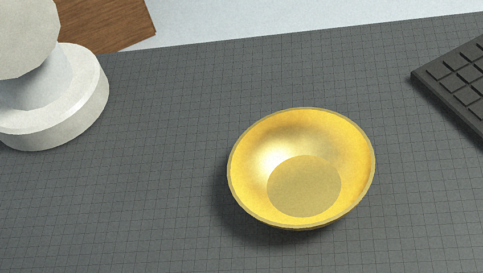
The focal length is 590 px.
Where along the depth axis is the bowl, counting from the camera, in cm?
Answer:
51.3 centimeters.
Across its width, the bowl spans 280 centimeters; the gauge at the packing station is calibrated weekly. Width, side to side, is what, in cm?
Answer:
280 centimeters can't be right. It looks like about 11.9 centimeters.
